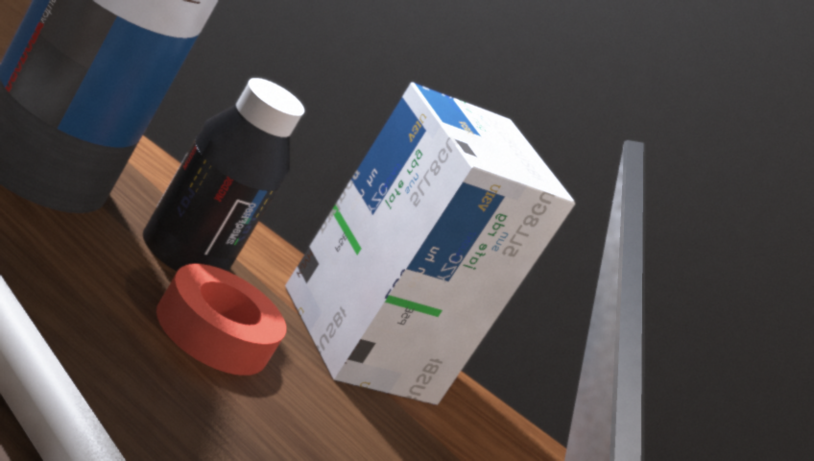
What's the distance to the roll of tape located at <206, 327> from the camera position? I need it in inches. 29.2 inches
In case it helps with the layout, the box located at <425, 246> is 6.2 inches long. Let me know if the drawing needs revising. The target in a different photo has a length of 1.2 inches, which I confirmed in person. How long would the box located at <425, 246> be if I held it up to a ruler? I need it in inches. 6.2 inches
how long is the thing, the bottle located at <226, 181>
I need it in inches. 4 inches
